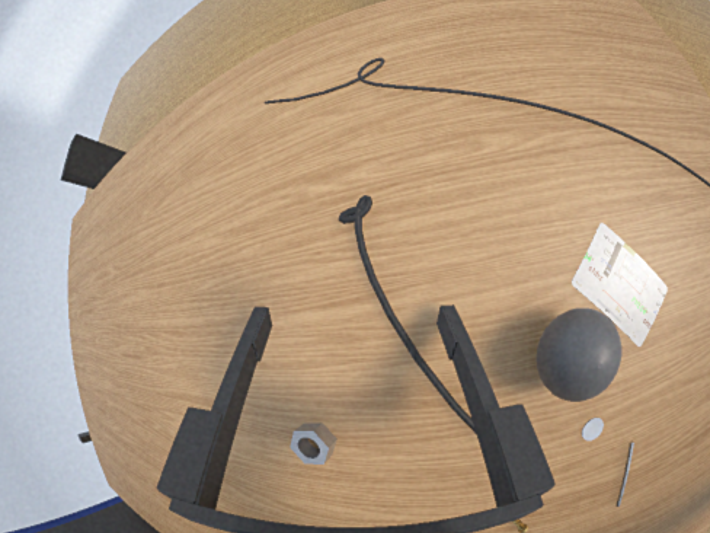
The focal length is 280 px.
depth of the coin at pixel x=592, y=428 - 13 cm
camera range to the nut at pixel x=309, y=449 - 19.9 cm
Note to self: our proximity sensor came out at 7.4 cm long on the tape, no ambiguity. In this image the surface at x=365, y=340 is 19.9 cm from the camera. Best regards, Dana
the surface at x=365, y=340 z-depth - 19.9 cm
